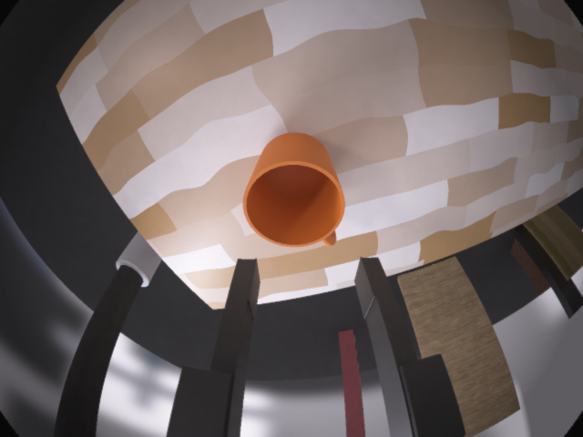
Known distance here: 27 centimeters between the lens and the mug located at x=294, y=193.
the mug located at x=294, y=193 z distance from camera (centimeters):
27
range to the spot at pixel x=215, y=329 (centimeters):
214
